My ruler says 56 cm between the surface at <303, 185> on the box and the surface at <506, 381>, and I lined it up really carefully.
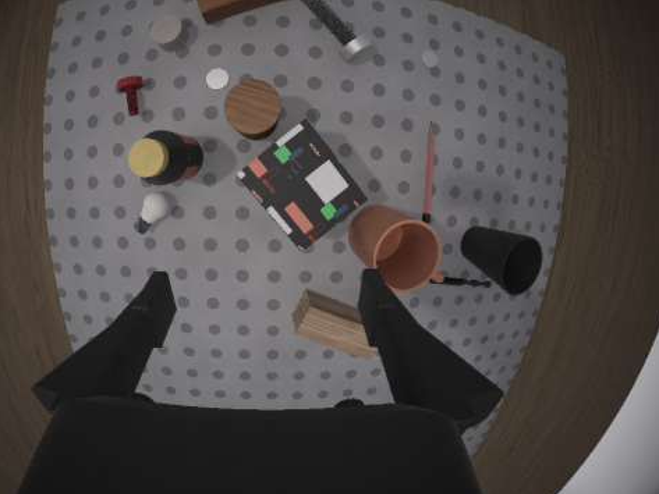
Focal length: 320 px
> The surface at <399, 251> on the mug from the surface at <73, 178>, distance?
42 cm
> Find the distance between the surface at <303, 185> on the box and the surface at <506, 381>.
56 cm
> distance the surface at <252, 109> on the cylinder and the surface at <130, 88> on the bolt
16.2 cm
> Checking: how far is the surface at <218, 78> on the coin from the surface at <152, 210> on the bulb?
16.4 cm
